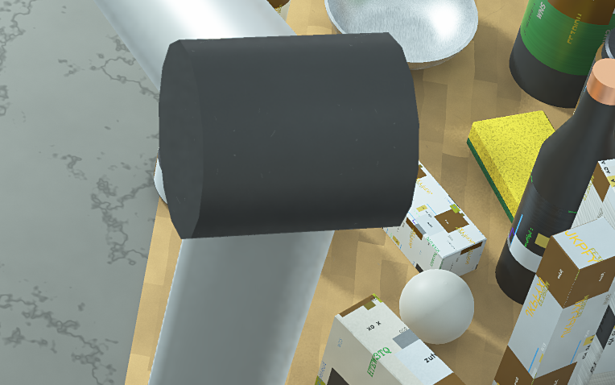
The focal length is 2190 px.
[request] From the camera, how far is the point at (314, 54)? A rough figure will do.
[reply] 106 centimeters
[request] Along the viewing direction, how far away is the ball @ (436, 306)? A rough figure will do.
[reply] 163 centimeters
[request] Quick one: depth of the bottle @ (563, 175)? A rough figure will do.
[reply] 161 centimeters
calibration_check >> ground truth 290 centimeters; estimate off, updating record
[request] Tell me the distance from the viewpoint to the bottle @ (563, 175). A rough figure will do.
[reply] 290 centimeters
